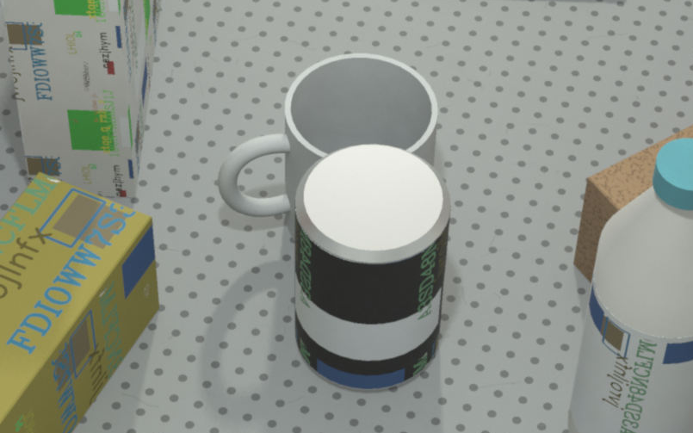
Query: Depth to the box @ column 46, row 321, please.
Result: 38 in.
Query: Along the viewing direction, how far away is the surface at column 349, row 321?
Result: The surface at column 349, row 321 sits about 39 in away.
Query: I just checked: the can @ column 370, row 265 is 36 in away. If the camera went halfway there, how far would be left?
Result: That would be 18 in.
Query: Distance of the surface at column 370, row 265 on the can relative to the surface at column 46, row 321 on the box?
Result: 6 in
